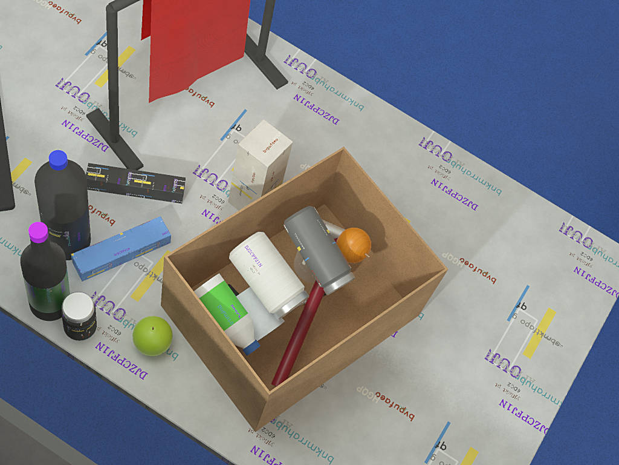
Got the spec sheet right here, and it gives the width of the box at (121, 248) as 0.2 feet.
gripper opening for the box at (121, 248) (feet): 0.2
